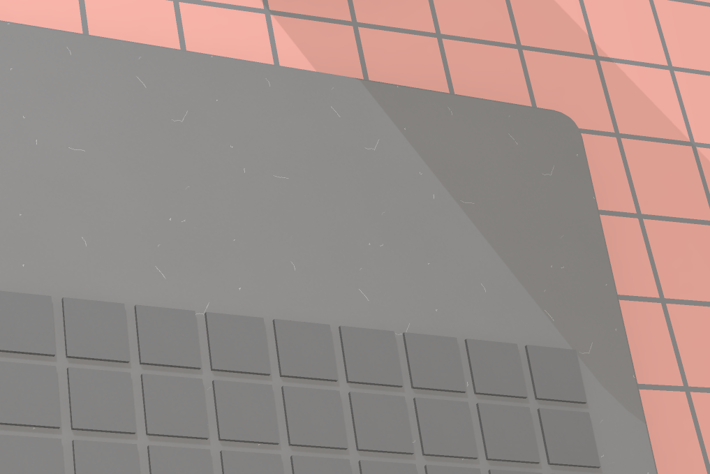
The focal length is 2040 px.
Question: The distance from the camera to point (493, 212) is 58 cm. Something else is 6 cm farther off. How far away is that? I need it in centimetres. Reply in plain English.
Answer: That comes to 64 cm.

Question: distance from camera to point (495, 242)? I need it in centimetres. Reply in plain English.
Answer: The camera is 57 cm from point (495, 242).

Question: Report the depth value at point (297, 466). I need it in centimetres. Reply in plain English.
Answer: 51 cm from the camera.

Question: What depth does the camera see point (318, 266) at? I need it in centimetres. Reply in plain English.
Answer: The depth is 54 cm.

